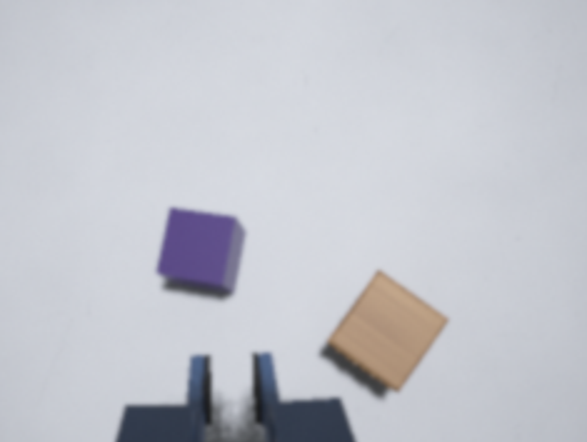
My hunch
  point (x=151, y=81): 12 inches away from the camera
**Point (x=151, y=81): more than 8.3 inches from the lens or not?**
yes

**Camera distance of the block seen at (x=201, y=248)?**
8.4 inches

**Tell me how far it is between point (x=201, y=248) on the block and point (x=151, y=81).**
3.8 inches

